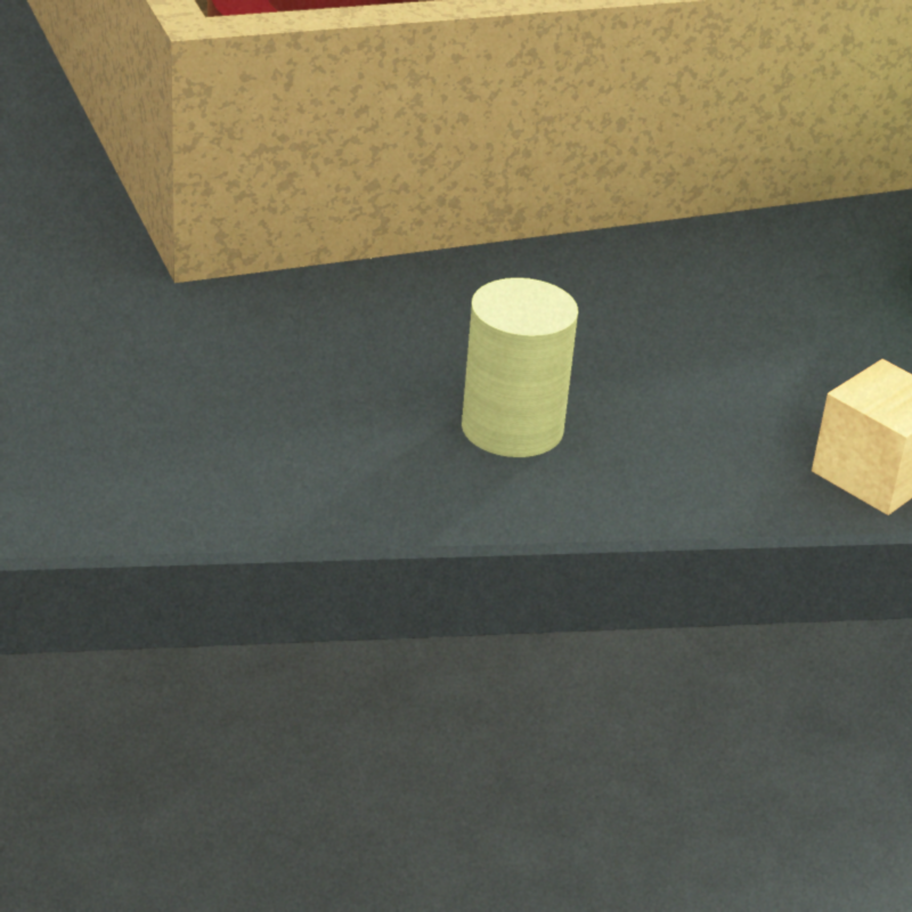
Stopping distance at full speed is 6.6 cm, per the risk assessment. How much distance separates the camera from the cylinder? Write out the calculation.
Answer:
Actual span: about 2.6 cm
Edges: (467, 363), (570, 372)
Apparent span = sqrt((570 - 467)^2 + (372 - 363)^2) = 103 px
Focal length: about 2100 px
Distance = focal length * actual span / apparent span = 2100 * 2.6 / 103 = 53.0 cm
